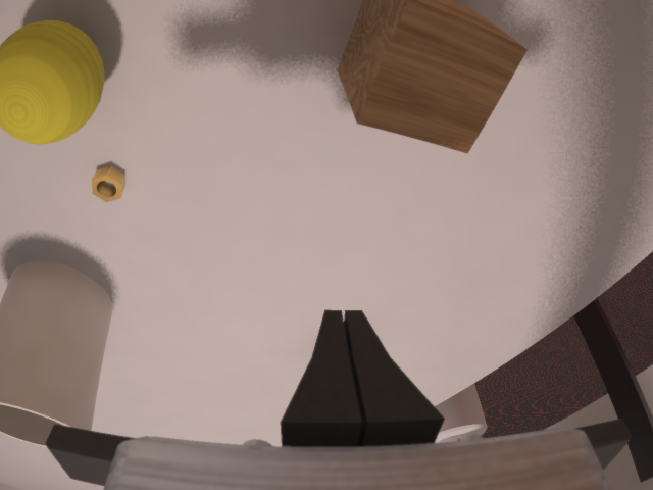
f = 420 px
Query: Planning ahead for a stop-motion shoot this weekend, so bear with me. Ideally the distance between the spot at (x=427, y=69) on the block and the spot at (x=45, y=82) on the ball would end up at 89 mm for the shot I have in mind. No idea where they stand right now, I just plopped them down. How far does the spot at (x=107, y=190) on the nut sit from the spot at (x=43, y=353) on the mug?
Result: 82 mm
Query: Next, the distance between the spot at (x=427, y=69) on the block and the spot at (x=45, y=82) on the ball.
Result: 103 mm
